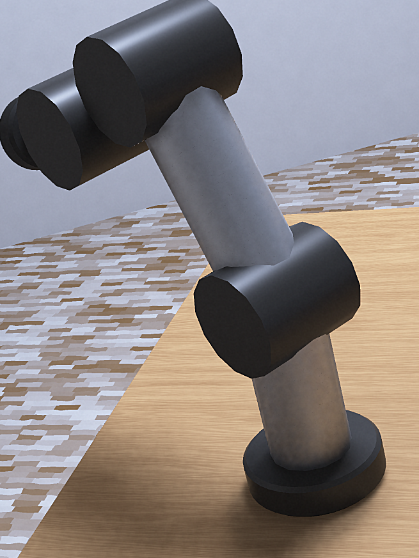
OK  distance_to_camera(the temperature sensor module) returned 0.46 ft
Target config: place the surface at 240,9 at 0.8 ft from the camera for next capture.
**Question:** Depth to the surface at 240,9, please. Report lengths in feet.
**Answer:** Roughly 13.5 ft.

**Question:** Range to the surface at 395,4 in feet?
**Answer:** Roughly 13.7 ft.

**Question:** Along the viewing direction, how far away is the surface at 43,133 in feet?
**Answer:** Roughly 4.2 ft.

